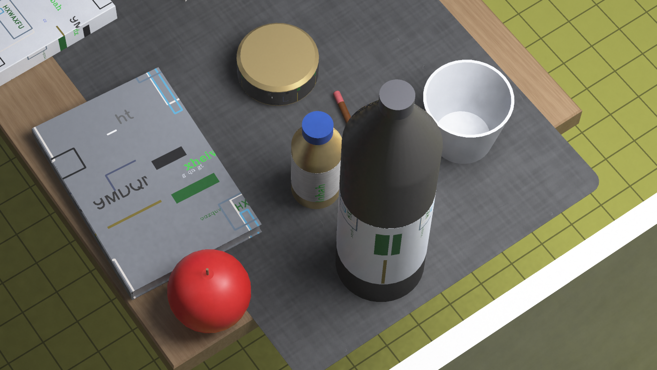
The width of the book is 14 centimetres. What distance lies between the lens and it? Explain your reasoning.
Physical span = 14.0 cm (given)
Endpoints: (83, 218), (208, 143)
Span in pixels = √((208 - 83)² + (218 - 143)²) = 146 px
Focal length ≈ 1730 px
Distance = focal length · physical span / span in pixels = 1730 · 14.0 / 146 = 165.9 cm
